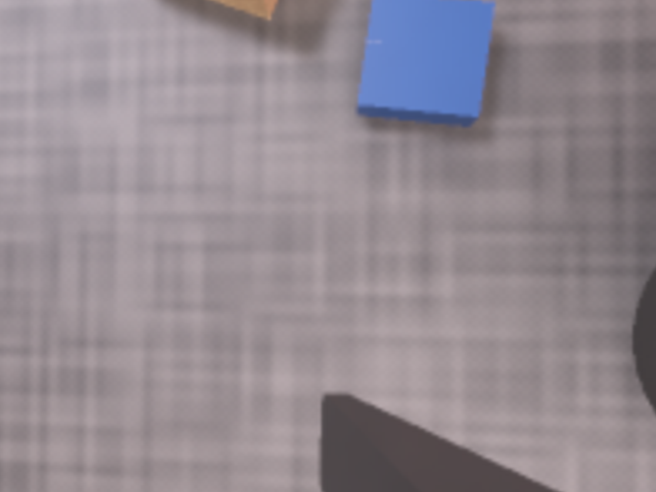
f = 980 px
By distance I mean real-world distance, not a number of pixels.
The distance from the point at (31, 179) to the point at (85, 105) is 0.026 m.
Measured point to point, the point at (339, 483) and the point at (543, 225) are 0.138 m apart.
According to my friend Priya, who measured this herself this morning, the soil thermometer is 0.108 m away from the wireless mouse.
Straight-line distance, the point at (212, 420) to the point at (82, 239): 0.061 m.
